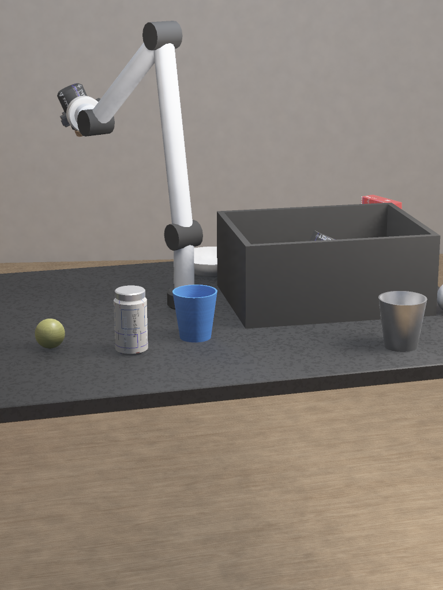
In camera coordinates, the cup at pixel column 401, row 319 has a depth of 2.19 m.
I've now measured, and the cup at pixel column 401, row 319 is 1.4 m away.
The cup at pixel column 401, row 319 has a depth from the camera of 1.4 m.
